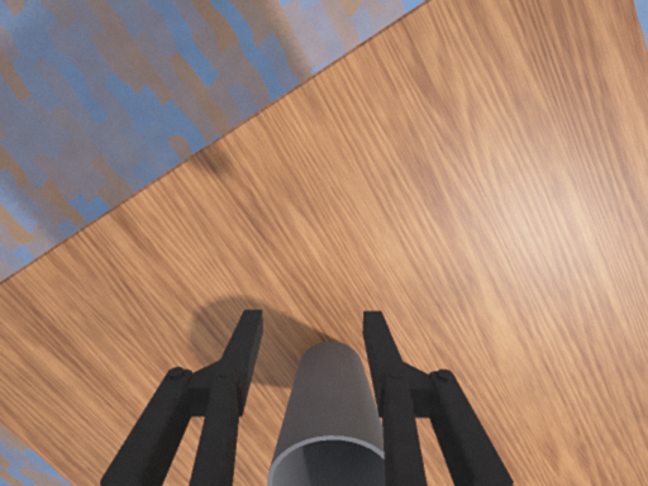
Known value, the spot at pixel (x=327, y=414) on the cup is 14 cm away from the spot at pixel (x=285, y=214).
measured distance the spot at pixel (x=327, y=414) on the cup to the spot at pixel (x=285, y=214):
14 cm.
